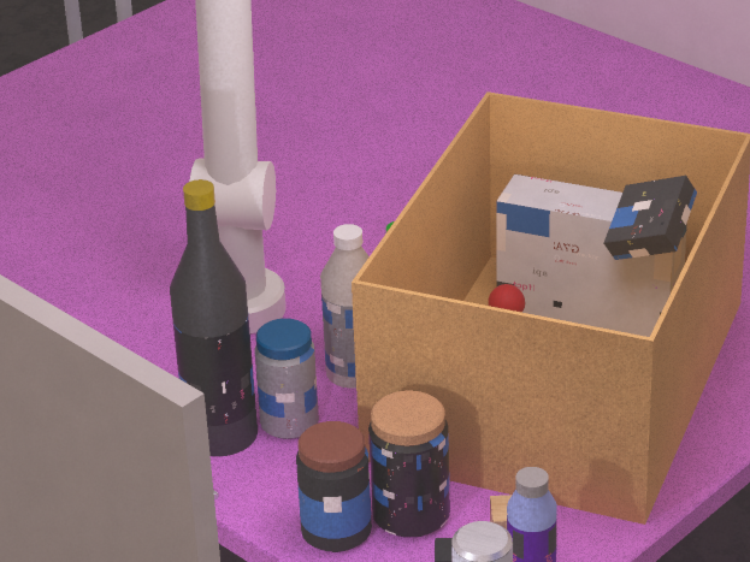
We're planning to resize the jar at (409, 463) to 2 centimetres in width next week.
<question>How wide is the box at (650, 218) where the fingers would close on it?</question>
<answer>Just about 8 centimetres.</answer>
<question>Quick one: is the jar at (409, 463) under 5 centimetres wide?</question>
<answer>No.</answer>
